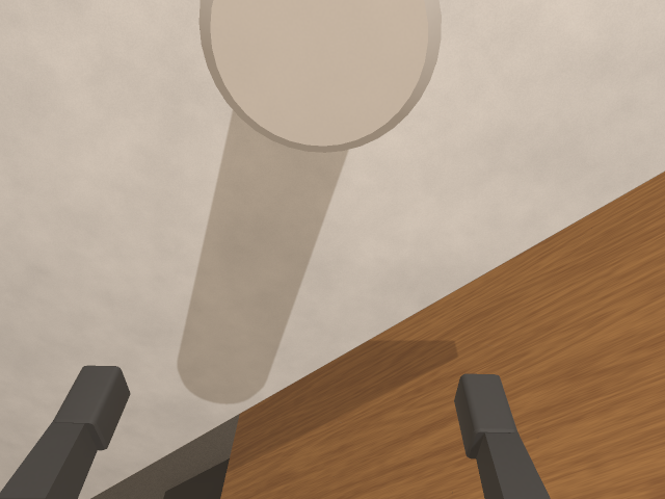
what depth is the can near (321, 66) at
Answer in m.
around 0.13 m
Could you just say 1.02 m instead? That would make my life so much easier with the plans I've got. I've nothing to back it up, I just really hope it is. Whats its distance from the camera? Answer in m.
around 0.13 m
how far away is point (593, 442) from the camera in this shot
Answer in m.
around 0.51 m
